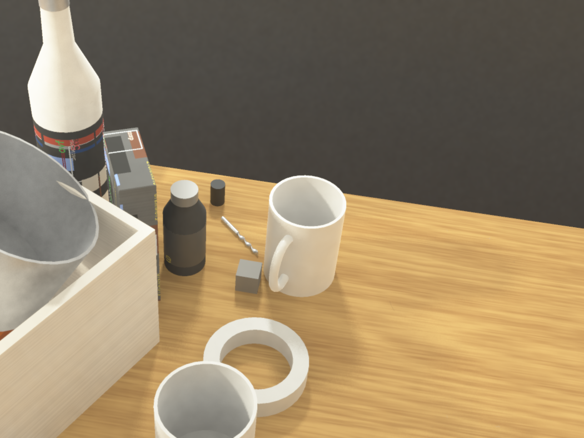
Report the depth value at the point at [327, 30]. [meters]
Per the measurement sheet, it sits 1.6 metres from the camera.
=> 1.6 metres
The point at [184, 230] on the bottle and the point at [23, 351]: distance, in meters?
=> 0.342 metres
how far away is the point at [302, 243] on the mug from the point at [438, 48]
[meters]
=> 0.586 metres
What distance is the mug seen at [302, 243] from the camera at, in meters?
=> 1.198 metres
